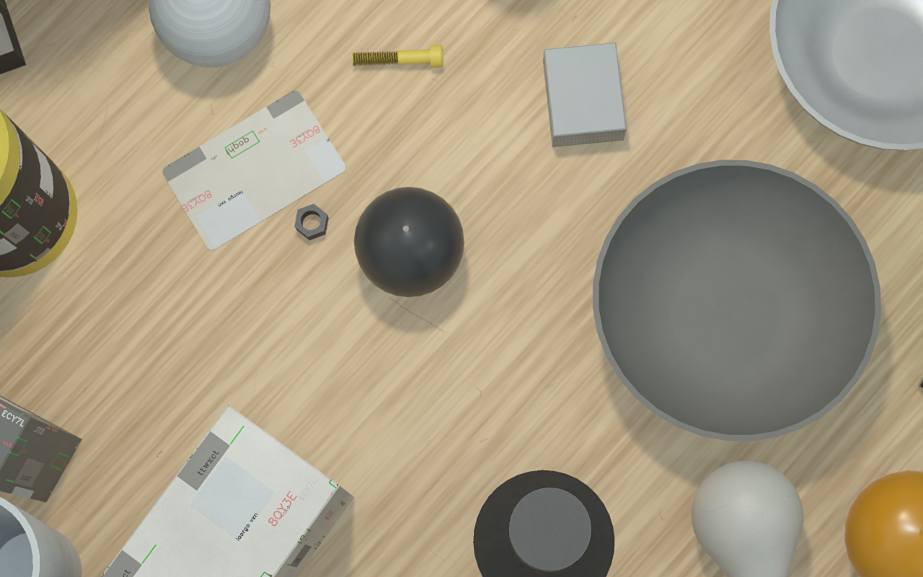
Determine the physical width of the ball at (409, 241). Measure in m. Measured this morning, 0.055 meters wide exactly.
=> 0.055
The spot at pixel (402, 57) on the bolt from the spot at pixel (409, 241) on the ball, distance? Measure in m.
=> 0.122
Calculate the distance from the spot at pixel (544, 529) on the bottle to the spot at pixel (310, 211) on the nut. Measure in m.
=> 0.309
